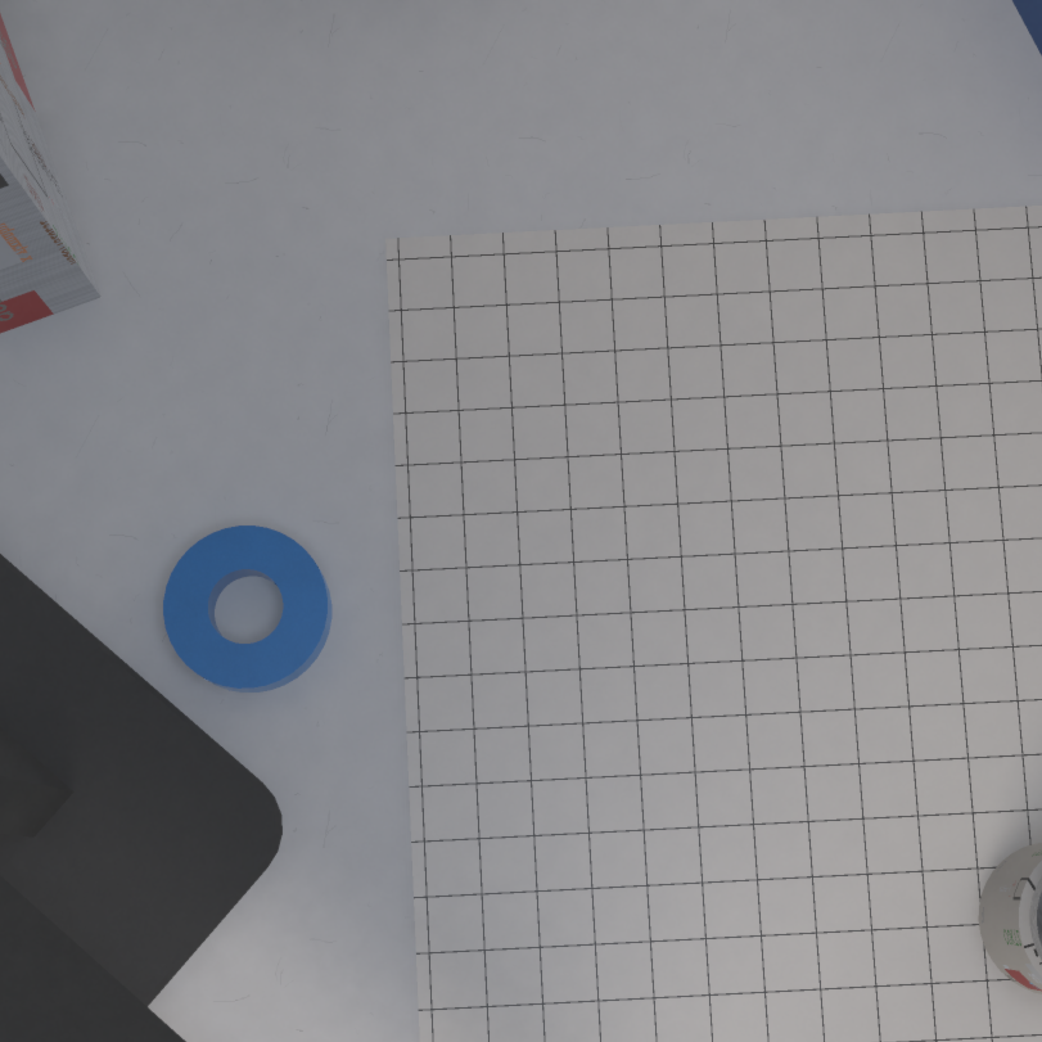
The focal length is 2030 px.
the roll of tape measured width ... 72 millimeters
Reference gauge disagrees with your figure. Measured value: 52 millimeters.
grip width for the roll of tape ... 52 millimeters
